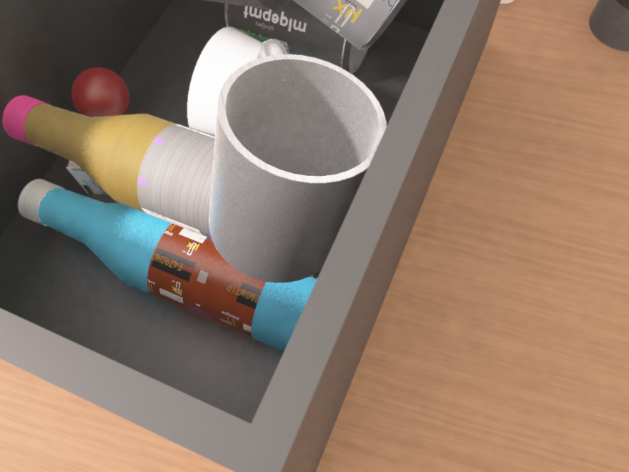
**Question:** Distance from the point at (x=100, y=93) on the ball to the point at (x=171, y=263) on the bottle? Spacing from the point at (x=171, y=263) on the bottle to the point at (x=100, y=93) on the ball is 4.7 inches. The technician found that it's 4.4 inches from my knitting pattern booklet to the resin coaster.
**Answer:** 4.7 inches, going by the figure you gave.

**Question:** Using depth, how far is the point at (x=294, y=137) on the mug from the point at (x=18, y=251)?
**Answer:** It comes to 8.7 inches.

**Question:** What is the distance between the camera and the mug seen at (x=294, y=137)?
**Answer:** The depth is 9.1 inches.

